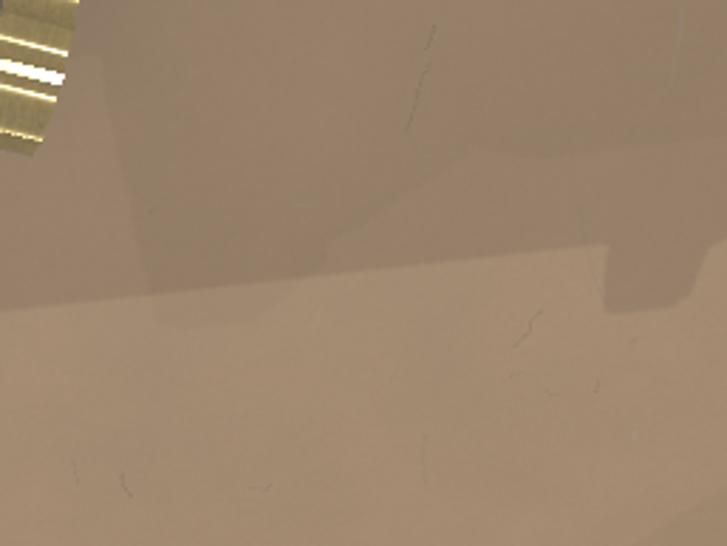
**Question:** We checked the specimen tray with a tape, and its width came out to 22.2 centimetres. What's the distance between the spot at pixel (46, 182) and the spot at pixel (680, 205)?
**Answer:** About 7.9 centimetres

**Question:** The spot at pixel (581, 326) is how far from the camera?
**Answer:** About 20.8 centimetres

